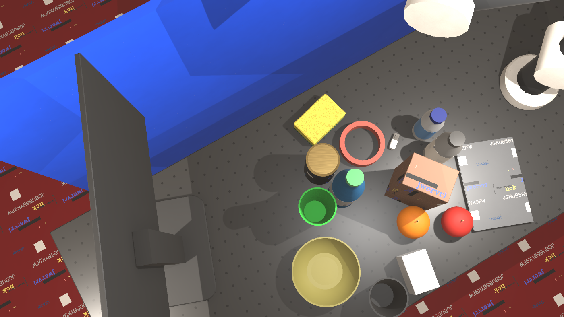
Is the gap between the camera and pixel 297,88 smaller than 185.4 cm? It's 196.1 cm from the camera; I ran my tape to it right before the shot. No.
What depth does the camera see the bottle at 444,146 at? 111.4 cm.
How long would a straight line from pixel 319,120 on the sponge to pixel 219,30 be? 31.1 cm.
